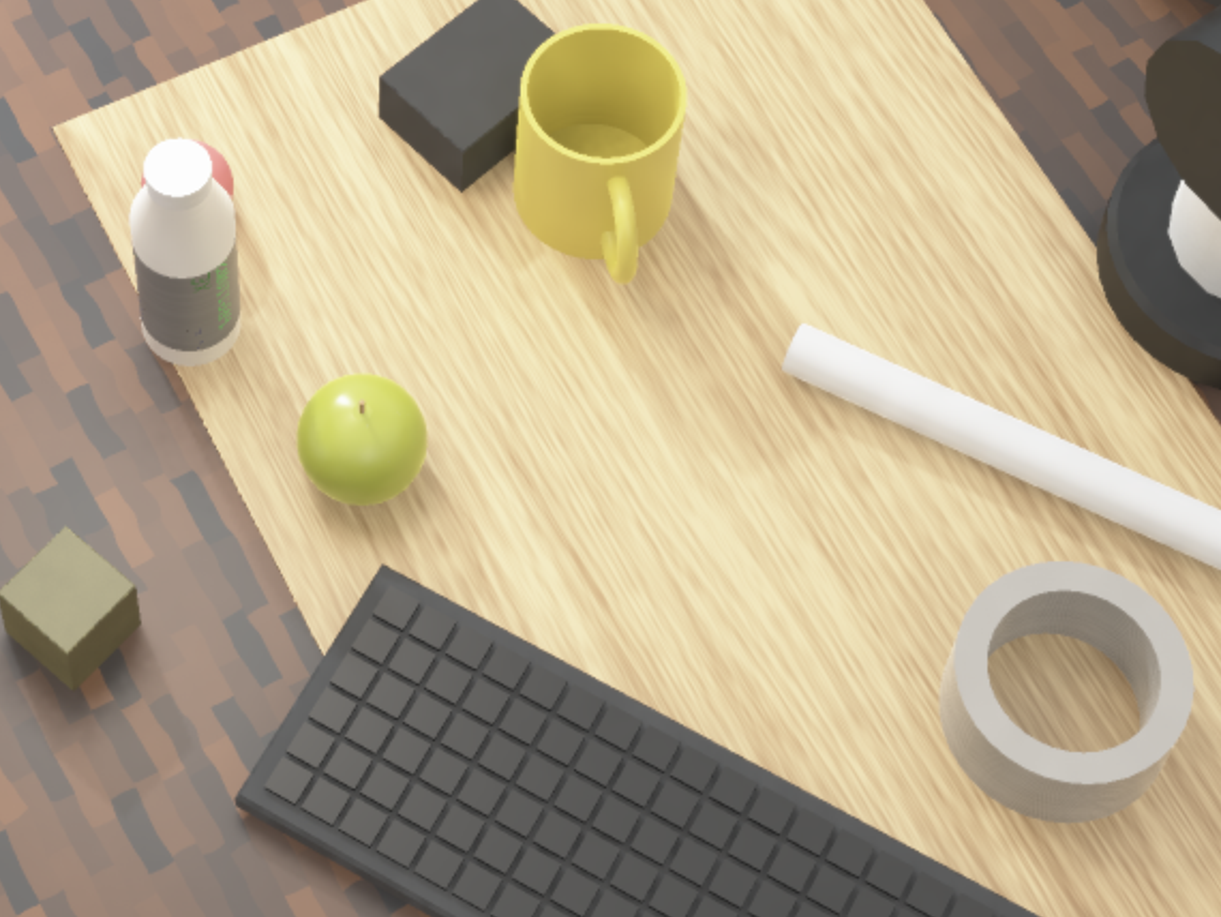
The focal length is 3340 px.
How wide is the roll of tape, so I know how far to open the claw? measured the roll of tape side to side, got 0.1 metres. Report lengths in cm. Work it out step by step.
Actual span ~ 10.0 cm (as stated)
No estimate is needed, so the answer is 10.0 cm.
